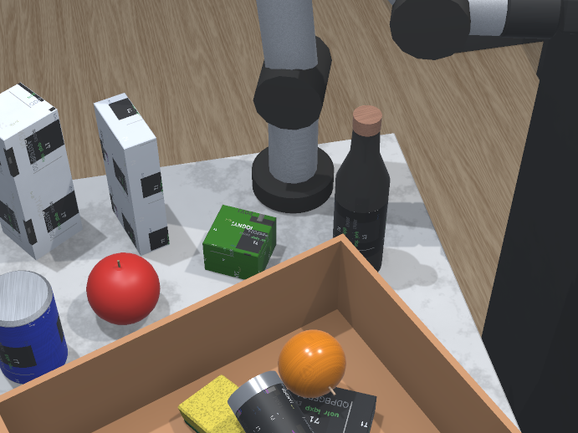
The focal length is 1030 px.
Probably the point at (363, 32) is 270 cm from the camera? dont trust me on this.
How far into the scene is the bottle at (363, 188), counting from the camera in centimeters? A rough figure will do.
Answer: 111
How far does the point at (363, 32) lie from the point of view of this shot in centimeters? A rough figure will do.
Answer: 301
